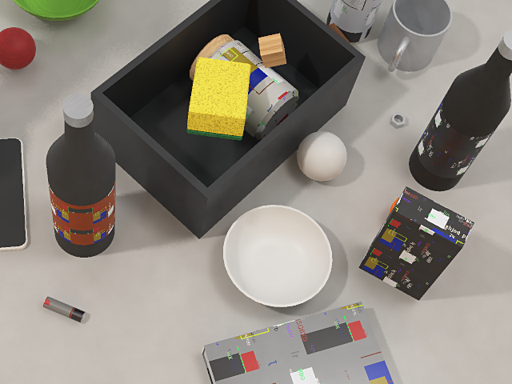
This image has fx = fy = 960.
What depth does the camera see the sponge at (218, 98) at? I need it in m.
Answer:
I'd estimate 1.169 m.
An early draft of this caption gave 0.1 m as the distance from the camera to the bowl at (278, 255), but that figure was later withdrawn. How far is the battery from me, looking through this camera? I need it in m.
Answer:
It's roughly 1.157 m from the lens.
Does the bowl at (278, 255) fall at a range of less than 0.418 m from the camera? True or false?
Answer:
false
